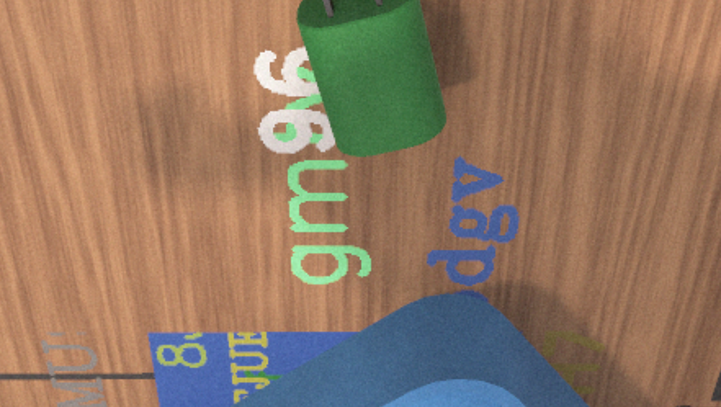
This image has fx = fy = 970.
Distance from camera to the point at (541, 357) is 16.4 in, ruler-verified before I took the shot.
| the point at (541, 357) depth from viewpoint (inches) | 16.4 |
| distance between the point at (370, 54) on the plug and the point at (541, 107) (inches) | 3.1 |
